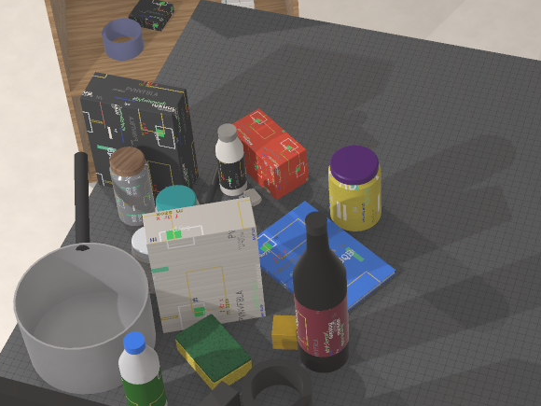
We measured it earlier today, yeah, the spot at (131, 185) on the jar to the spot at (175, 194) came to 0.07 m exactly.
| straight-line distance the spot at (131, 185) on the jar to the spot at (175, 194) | 0.07 m |
